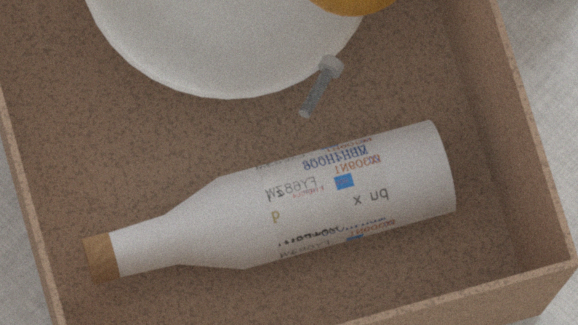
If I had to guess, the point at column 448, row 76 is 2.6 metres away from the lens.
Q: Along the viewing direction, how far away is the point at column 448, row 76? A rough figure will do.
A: 1.9 metres
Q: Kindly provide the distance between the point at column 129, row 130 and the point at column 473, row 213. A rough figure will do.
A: 0.2 metres
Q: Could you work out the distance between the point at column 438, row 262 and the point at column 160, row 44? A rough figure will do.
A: 0.2 metres
